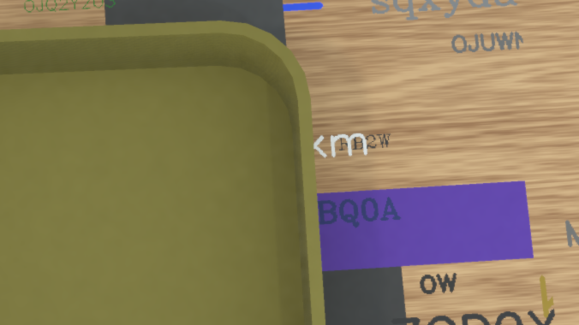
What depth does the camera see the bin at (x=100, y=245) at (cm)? 106.1 centimeters
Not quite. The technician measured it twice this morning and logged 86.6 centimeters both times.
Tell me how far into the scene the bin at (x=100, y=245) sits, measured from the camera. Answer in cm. 86.6 centimeters
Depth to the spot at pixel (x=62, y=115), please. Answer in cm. 88 centimeters
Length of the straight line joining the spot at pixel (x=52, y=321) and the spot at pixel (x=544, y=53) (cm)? 22.4 centimeters
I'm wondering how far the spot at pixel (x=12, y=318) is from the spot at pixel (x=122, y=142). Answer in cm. 8.2 centimeters
